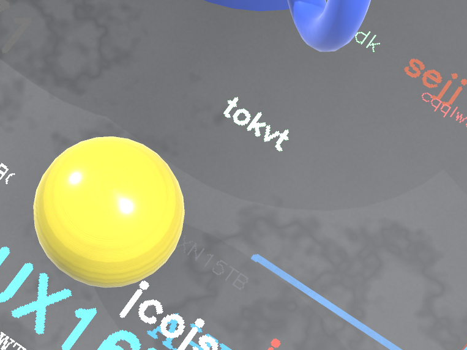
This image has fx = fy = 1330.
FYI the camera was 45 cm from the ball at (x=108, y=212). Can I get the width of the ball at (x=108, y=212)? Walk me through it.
Distance from the camera = 45.0 cm (as stated)
Edges: (47, 169), (171, 254)
Apparent span = √((171 - 47)² + (254 - 169)²) = 150 px
Physical span = distance from the camera · apparent span / focal length = 45.0 · 150 / 1330 = 5.1 cm
